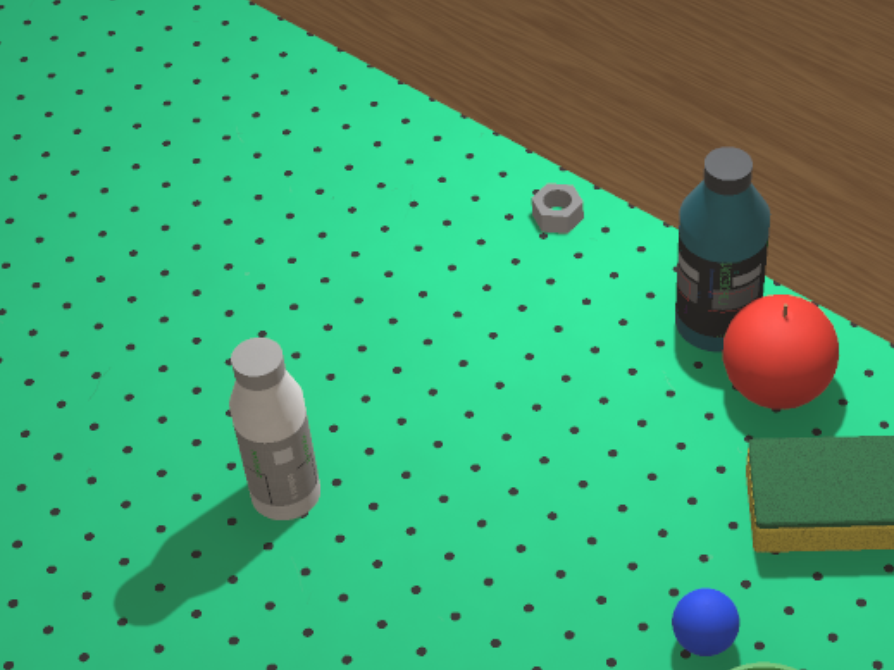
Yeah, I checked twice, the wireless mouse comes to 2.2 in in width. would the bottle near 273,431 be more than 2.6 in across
No.

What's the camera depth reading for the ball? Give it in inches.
43.5

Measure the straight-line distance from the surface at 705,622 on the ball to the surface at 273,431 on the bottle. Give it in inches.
11

